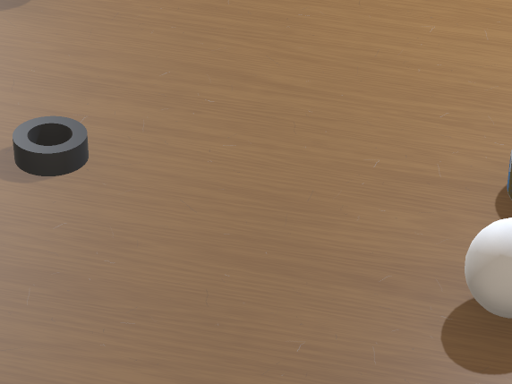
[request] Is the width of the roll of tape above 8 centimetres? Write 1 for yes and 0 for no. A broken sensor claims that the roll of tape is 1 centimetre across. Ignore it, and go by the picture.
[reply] 0.
